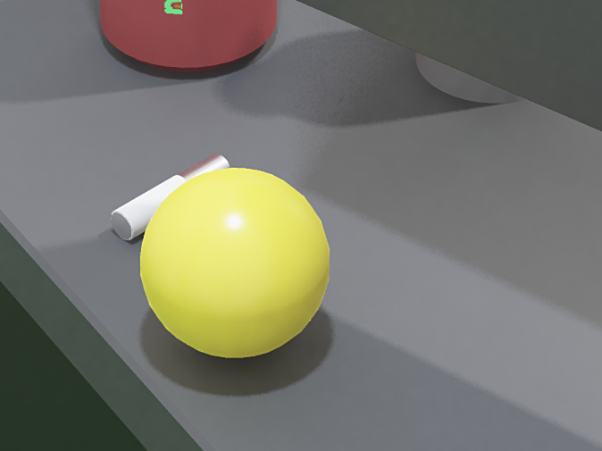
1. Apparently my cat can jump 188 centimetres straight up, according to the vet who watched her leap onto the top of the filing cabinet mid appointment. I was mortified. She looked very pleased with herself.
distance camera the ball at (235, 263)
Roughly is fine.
Approximately 92 centimetres.
